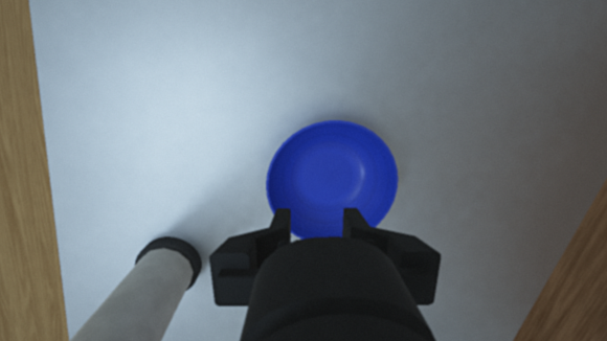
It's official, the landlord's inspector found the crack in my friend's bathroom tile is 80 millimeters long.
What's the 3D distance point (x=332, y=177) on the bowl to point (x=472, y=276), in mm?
It comes to 293 millimeters.
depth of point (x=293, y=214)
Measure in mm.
Somewhere near 348 millimeters.
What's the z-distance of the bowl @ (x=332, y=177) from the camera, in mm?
Its depth is about 356 millimeters.
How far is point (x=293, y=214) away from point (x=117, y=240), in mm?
approx 262 millimeters
